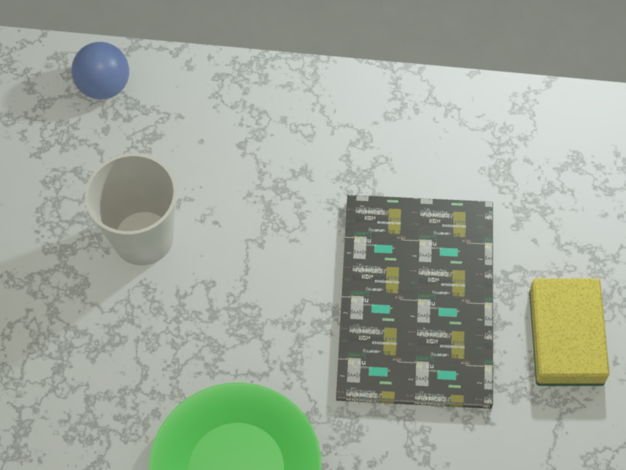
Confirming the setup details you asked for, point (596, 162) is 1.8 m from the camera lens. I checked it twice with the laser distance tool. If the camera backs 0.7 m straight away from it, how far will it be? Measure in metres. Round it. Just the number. 2.5
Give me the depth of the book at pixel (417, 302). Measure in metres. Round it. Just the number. 1.7
